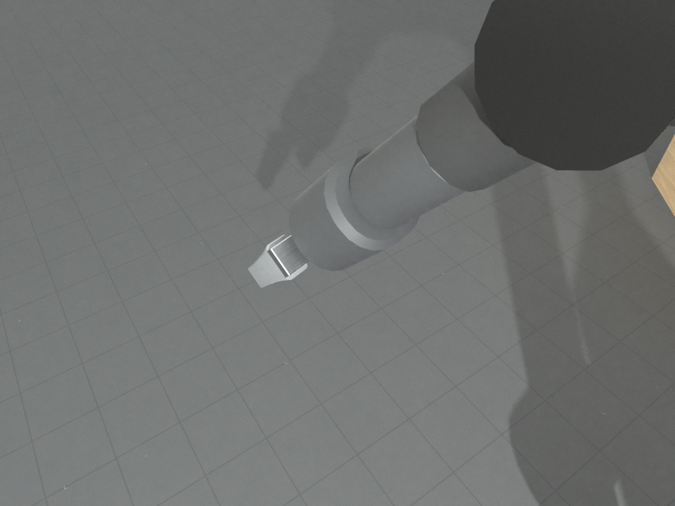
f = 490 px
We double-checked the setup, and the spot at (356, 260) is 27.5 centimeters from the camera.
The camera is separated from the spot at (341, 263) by 27.8 centimeters.
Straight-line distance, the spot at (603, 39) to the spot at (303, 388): 39.5 centimeters.
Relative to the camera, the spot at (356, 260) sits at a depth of 27.5 centimeters.
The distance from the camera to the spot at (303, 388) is 46.4 centimeters.
